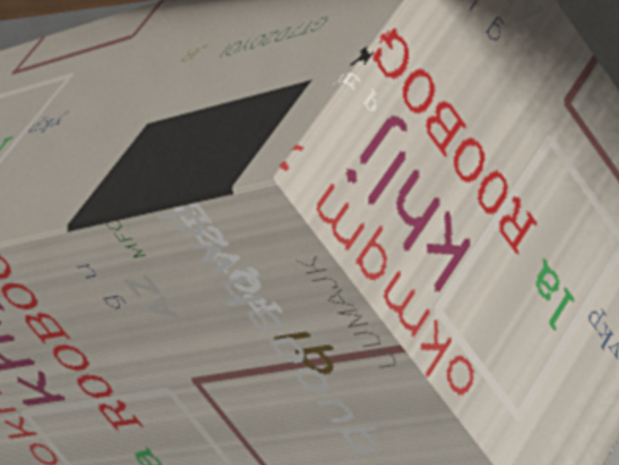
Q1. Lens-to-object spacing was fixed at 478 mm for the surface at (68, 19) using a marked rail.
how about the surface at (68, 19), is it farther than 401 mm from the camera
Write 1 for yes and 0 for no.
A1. 1

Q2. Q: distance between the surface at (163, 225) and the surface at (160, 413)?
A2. 38 mm

